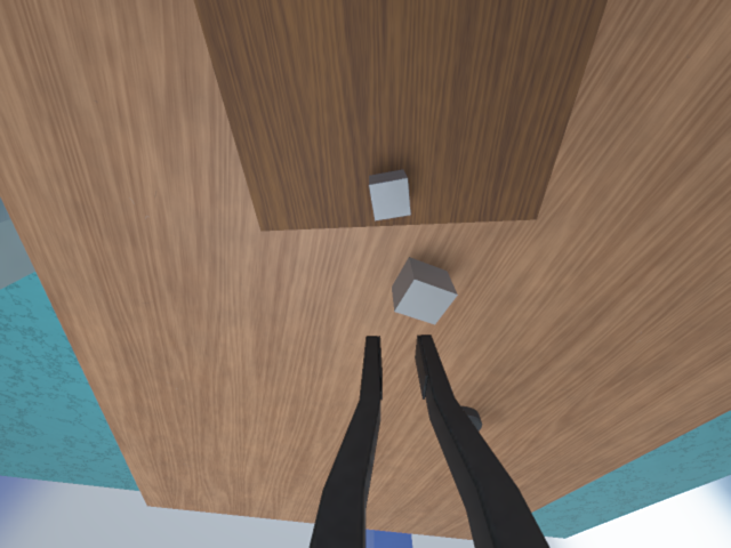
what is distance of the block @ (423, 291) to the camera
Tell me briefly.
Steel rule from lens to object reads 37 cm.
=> Based on your figure, 37 cm.
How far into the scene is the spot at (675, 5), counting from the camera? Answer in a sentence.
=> The camera is 25.3 cm from the spot at (675, 5).
